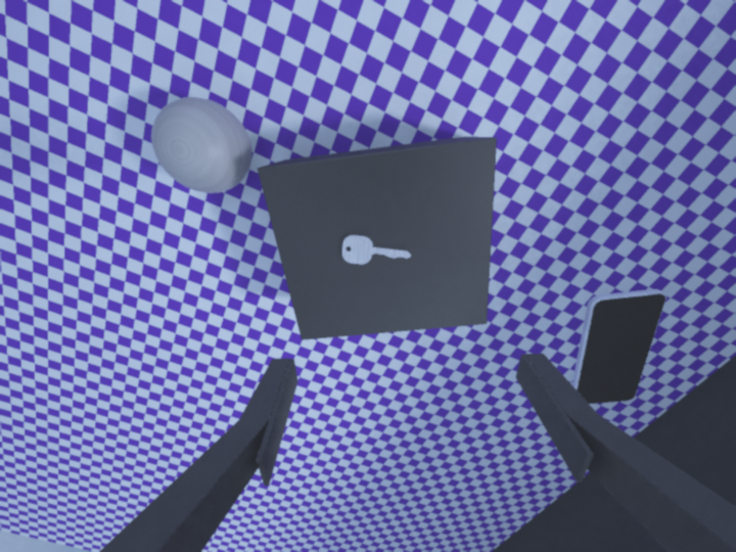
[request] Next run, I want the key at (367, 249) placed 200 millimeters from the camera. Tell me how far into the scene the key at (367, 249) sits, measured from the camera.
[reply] 221 millimeters
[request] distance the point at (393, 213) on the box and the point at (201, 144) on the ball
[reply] 136 millimeters
